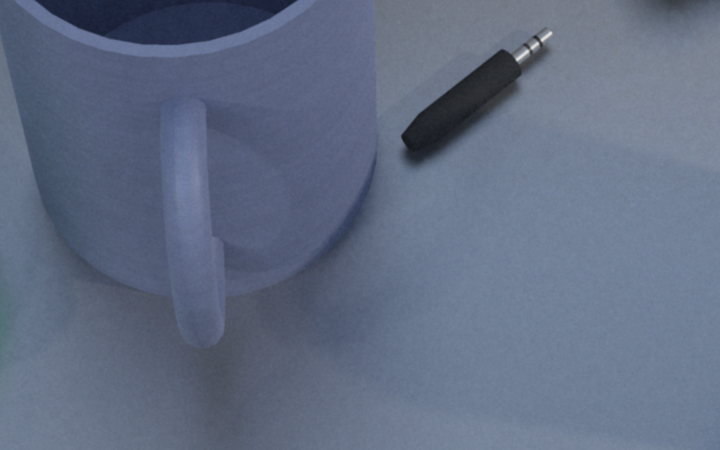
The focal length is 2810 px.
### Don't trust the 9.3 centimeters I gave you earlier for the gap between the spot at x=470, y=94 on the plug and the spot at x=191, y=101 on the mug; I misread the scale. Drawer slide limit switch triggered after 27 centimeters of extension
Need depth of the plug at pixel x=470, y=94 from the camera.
70.9 centimeters.

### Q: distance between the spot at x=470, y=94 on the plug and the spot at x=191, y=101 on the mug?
12.1 centimeters.

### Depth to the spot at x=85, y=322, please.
68.9 centimeters.

